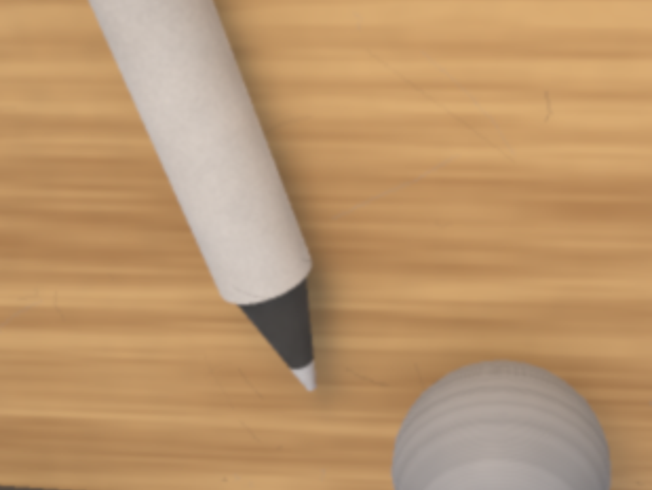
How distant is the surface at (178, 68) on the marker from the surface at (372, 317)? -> It comes to 6.6 centimeters.
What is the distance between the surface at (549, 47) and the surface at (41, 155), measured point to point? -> Around 9.6 centimeters, point to point.
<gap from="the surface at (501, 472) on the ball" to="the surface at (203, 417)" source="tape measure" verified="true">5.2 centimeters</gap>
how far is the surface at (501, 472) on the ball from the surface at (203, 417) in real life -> That's given as 5.2 centimeters.
